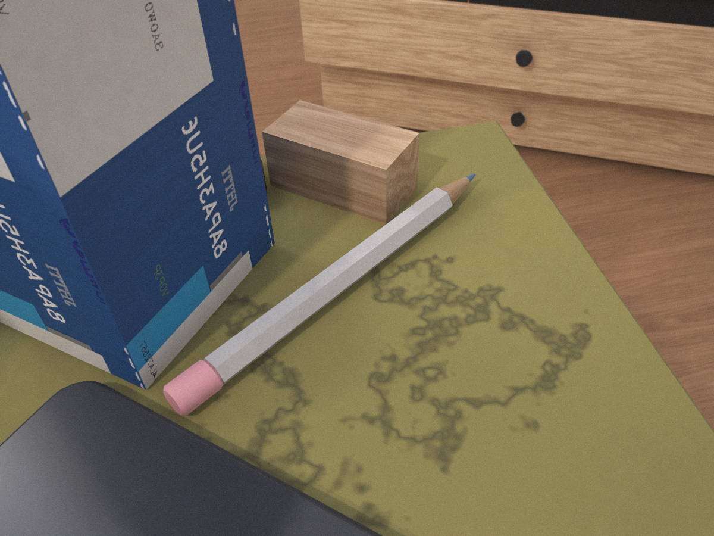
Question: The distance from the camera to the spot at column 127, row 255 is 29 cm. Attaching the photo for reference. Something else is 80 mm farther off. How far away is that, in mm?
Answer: 370 mm.

